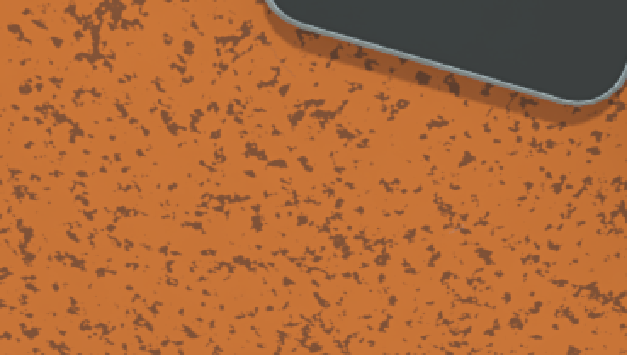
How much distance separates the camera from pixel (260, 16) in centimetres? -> About 20.7 cm.
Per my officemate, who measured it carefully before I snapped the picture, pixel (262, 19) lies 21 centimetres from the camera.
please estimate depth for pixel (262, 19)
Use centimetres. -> 21 cm.
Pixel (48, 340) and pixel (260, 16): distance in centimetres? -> About 11 cm.
